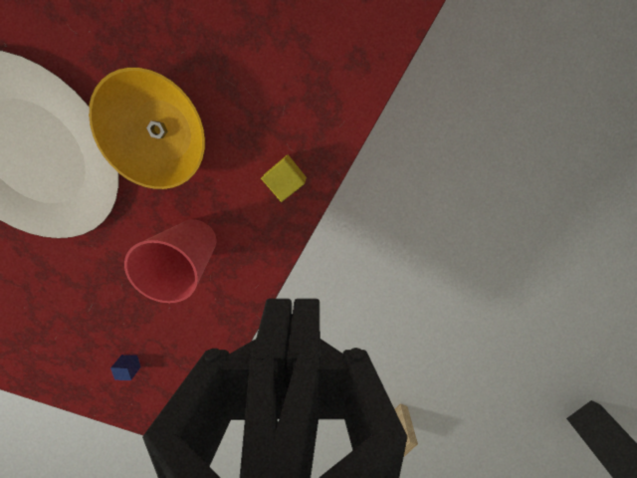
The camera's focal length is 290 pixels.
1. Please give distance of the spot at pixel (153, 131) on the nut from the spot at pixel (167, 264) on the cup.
Roughly 18 centimeters
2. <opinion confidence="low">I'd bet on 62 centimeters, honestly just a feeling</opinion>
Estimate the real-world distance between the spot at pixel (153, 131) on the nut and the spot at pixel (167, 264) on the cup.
Roughly 18 centimeters
